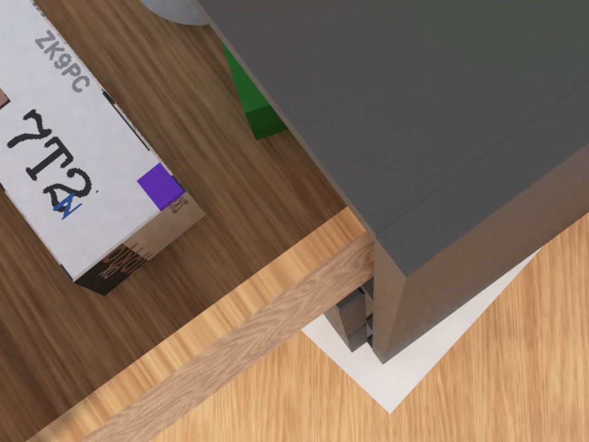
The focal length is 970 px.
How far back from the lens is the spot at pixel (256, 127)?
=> It's 33.9 cm away.
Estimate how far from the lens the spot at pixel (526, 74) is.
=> The camera is 21.5 cm from the spot at pixel (526, 74).
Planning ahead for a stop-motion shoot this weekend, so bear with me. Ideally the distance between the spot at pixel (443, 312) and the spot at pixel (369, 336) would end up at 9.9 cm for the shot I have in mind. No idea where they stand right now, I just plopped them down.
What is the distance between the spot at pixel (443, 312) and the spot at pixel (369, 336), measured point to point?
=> I'd say 9.7 cm.
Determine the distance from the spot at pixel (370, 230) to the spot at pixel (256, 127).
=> Somewhere around 13.2 cm.
